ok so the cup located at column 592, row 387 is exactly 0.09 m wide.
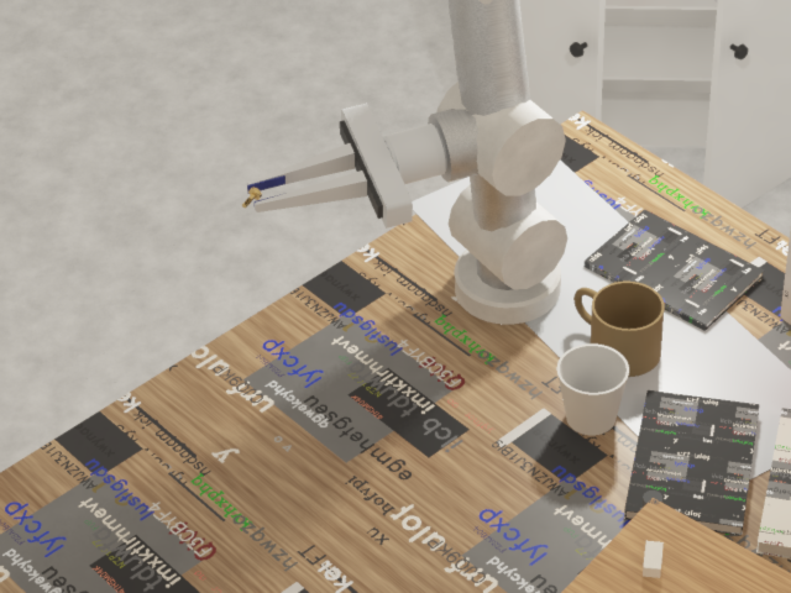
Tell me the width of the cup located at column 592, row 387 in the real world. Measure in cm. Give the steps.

Physical size ~ 9.0 cm (your figure)
There's nothing to calculate: the width is 9.0 cm.
